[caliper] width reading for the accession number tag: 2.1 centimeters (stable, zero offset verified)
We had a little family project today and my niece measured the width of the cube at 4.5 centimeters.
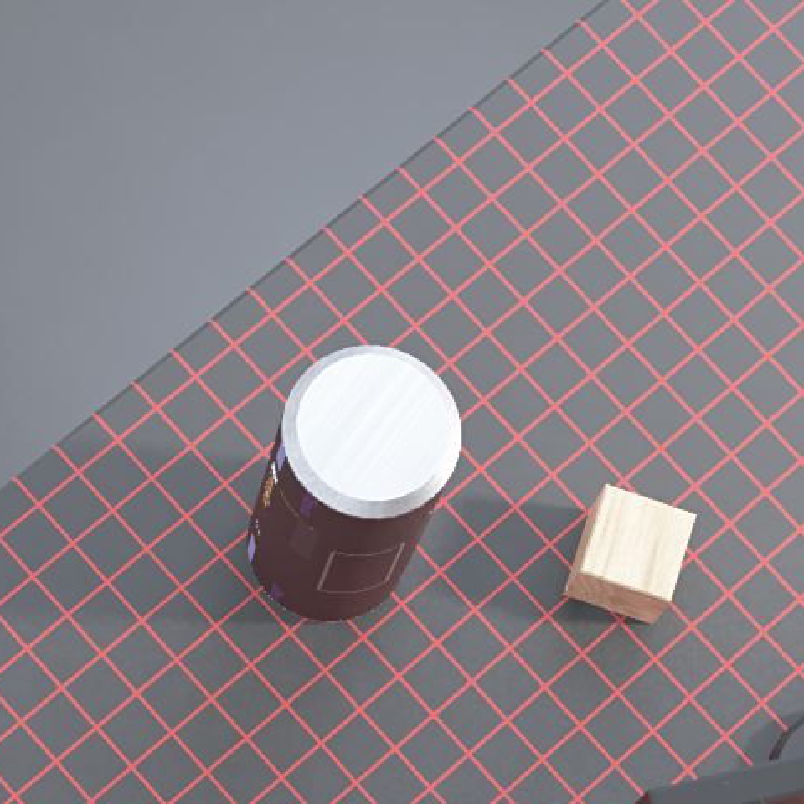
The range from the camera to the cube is 161.4 centimeters.
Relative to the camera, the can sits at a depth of 146.1 centimeters.
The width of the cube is 4.5 centimeters.
